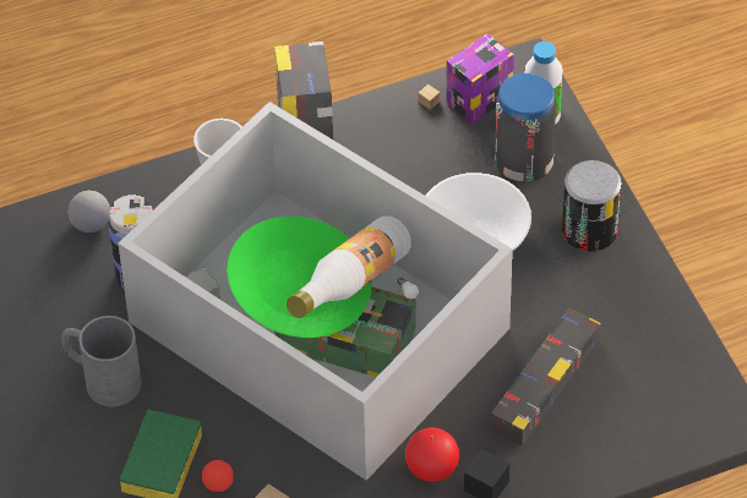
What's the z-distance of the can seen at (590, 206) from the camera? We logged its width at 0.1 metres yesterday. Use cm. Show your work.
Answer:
True size = 10.0 cm (from the question)
Edges: (563, 204), (618, 207)
Size in pixels = sqrt((618 - 563)**2 + (207 - 204)**2) = 55 px
Focal length ~ 2900 px
Distance from the camera = focal length * true size / size in pixels = 2900 * 10.0 / 55 = 527.3 cm
